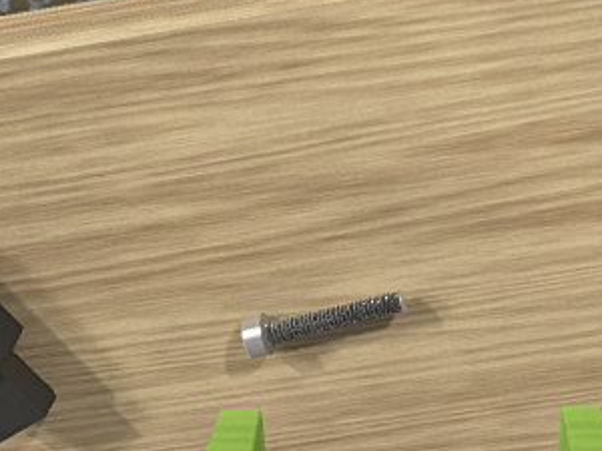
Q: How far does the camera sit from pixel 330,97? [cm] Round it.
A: about 19 cm
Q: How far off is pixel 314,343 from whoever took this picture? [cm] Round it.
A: about 22 cm
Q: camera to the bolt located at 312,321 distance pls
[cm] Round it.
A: about 21 cm
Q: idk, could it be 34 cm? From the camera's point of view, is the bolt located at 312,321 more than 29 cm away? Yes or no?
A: no
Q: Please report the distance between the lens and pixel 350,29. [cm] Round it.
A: about 18 cm
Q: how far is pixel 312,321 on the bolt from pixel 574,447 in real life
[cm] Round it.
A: about 8 cm
